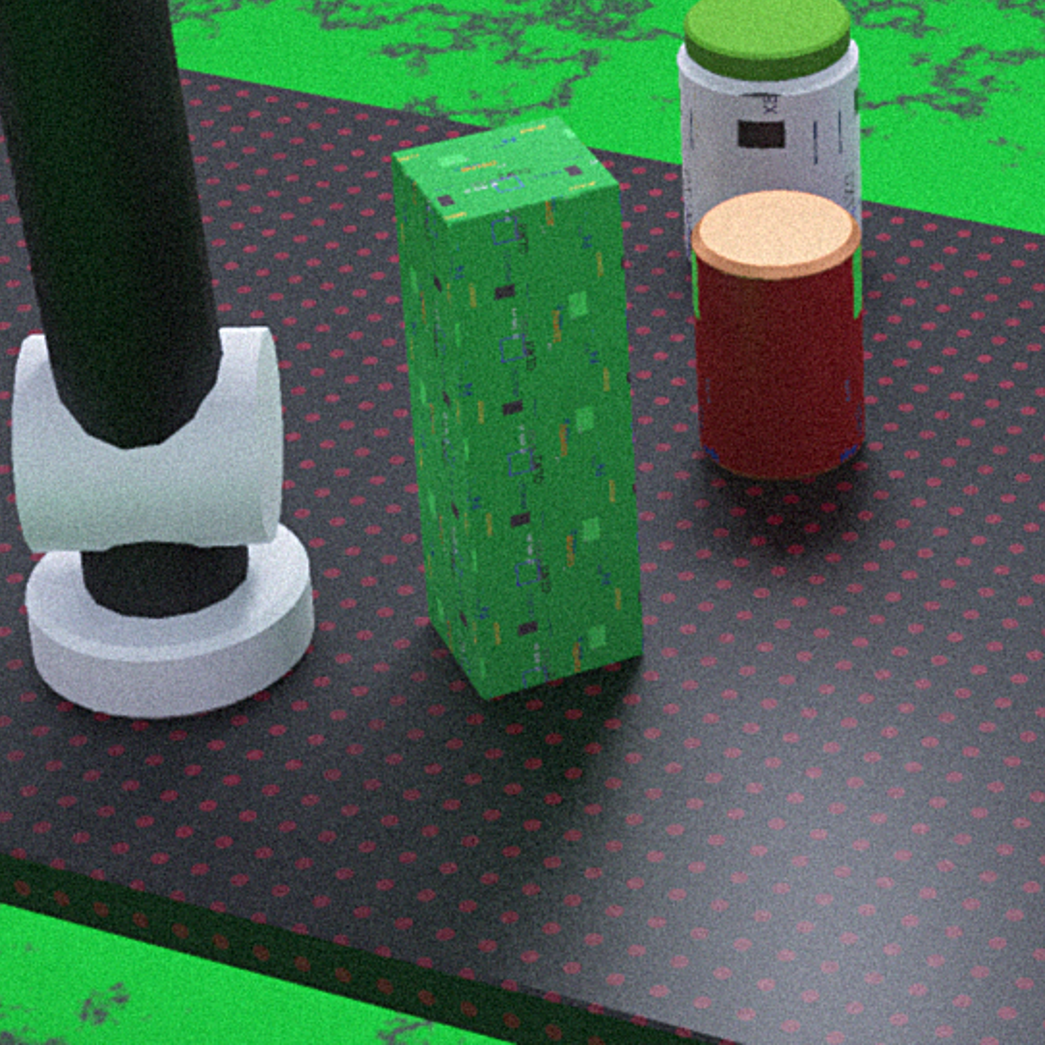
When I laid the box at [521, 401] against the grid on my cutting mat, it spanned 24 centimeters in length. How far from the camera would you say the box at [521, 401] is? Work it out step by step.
Physical size = 24.0 cm (your figure)
Opposite edges: (501, 128), (547, 682)
Size in pixels = √((547 − 501)² + (682 − 128)²) = 556 px
Focal length ≈ 4020 px
Distance from the camera = focal length × physical size ÷ size in pixels = 4020 × 24.0 ÷ 556 = 173.5 cm
